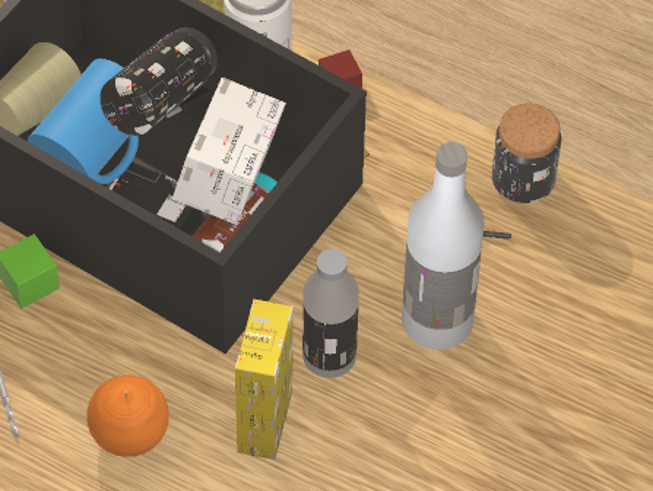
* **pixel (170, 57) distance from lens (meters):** 2.89
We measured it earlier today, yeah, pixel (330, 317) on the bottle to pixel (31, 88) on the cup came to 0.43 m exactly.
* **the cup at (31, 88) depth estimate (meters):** 2.99
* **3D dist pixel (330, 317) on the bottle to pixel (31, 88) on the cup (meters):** 0.43
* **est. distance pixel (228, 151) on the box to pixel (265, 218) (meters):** 0.1
